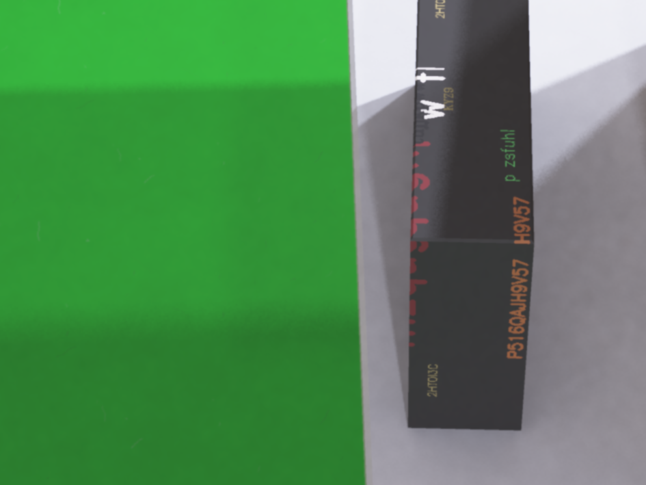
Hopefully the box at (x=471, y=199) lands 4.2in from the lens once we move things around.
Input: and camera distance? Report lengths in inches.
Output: approximately 28.4in
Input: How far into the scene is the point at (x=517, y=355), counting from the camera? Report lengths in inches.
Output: approximately 29.4in
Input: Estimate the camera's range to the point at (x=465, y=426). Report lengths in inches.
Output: approximately 30.5in
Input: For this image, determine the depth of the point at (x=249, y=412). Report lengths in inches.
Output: approximately 63in
